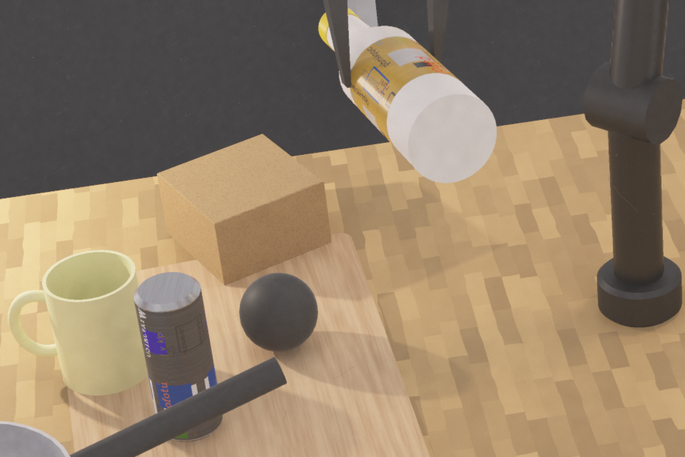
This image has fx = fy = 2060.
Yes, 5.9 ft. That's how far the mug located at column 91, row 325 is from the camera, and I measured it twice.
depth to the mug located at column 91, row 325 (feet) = 5.9
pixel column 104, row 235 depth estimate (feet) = 6.8
